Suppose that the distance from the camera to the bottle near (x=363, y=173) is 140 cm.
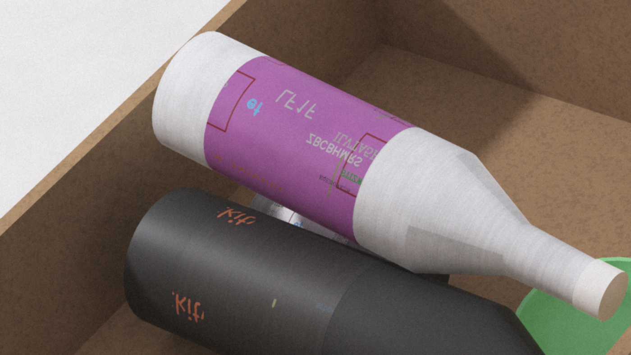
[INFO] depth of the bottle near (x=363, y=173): 140 cm.
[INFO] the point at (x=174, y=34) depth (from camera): 176 cm.
